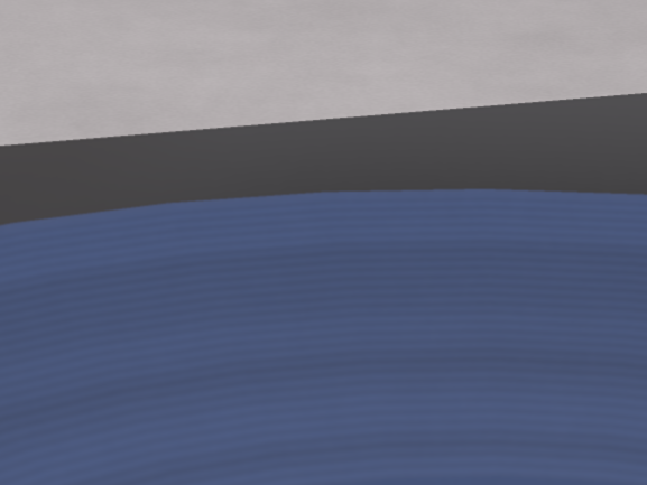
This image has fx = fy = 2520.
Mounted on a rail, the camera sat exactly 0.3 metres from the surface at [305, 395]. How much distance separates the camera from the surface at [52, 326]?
0.303 metres
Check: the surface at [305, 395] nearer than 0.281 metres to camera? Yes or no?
No
